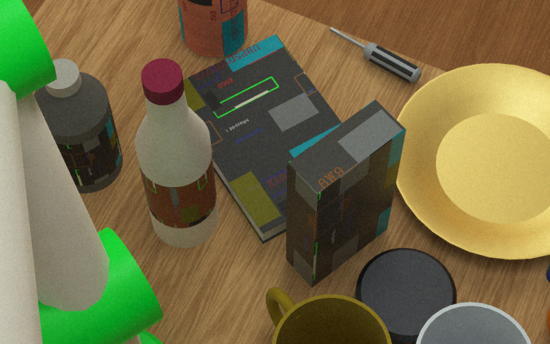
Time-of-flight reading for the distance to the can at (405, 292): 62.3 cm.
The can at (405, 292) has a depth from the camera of 62.3 cm.
